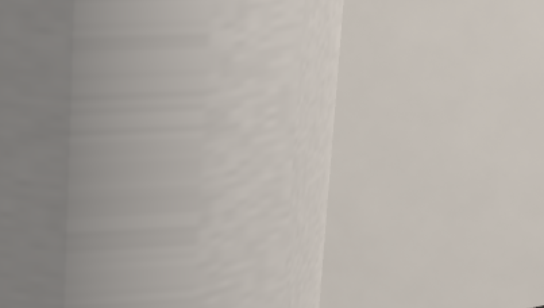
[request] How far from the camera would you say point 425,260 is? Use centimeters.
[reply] 231.4 centimeters.
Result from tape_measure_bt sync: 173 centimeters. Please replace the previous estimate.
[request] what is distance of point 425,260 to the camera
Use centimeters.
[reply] 173 centimeters.
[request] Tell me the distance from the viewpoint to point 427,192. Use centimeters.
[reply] 172.1 centimeters.
